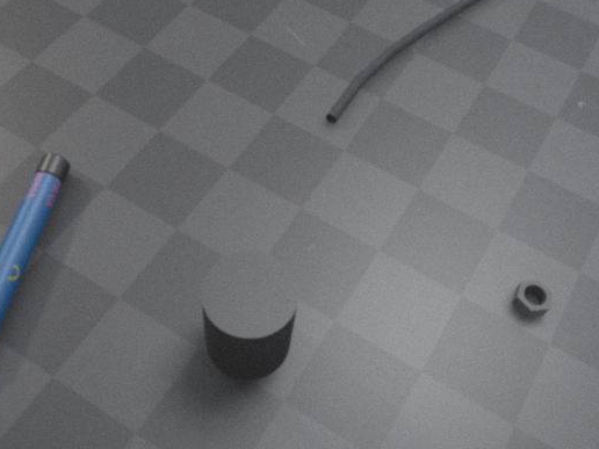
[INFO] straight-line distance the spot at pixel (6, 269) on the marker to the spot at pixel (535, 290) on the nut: 20 cm.
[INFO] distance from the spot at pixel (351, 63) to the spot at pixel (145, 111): 10 cm.
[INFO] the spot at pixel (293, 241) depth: 28 cm.
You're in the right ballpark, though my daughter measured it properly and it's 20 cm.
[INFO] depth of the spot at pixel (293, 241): 20 cm.
